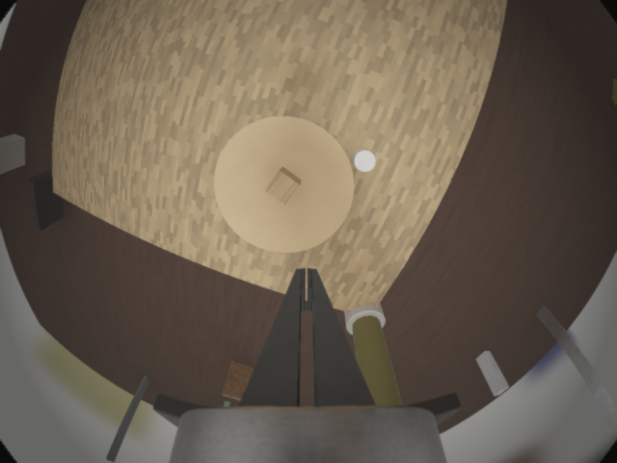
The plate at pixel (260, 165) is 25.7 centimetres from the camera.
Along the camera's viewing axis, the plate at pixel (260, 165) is 25.7 centimetres out.
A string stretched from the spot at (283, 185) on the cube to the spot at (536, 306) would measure 184.8 centimetres.
